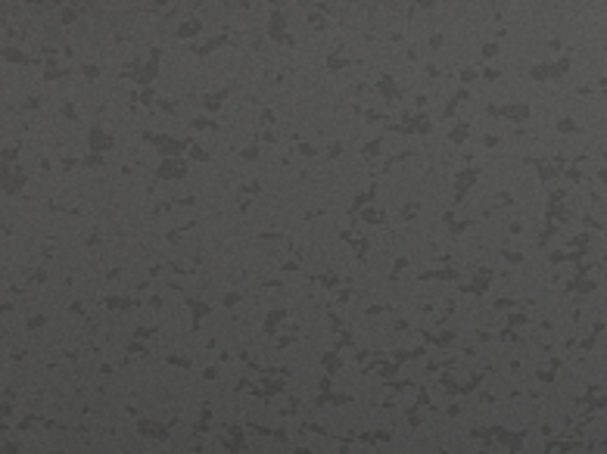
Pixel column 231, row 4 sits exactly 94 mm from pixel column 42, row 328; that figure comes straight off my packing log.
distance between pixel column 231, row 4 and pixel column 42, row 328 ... 94 mm.
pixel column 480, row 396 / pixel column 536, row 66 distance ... 91 mm.
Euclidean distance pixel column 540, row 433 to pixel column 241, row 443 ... 74 mm.
